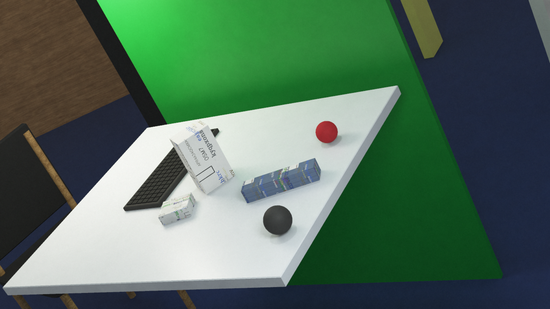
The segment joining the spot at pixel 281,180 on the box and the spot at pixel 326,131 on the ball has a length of 0.6ft.
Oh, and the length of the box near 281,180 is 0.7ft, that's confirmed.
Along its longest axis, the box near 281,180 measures 0.7ft.
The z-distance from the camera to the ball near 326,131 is 8.1ft.
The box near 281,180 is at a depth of 7.8ft.
